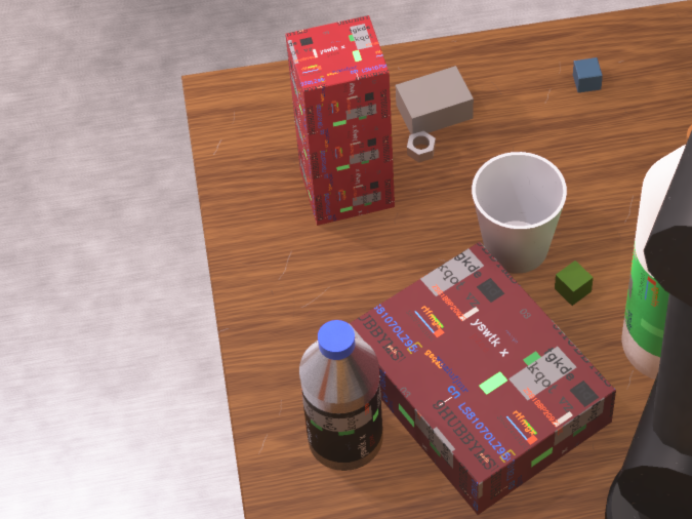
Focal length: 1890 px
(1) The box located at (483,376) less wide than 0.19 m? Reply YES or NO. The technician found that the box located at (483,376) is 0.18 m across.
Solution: YES.
